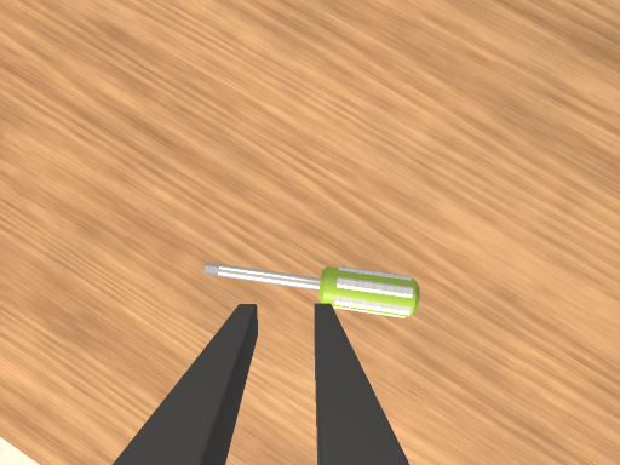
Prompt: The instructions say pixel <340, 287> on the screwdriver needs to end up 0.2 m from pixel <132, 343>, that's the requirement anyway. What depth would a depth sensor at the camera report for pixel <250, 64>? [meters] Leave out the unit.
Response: 0.234

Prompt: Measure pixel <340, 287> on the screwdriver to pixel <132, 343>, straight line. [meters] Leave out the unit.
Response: 0.153

